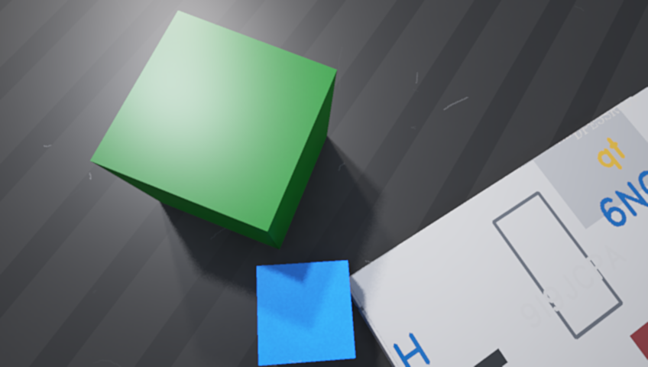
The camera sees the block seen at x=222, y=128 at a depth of 119 millimeters.
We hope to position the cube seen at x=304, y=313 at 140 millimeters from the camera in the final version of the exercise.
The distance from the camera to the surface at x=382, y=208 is 173 millimeters.
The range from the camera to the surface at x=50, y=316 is 155 millimeters.
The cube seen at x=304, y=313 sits 130 millimeters from the camera.
